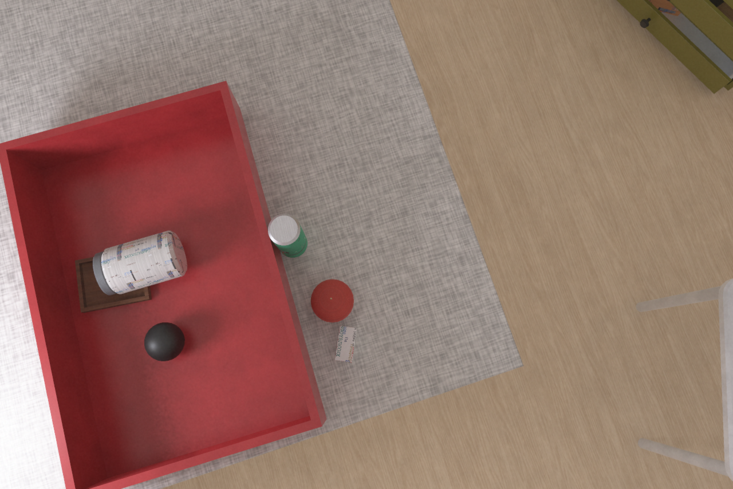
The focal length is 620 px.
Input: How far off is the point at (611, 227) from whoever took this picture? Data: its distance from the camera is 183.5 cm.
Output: 183.5 cm.
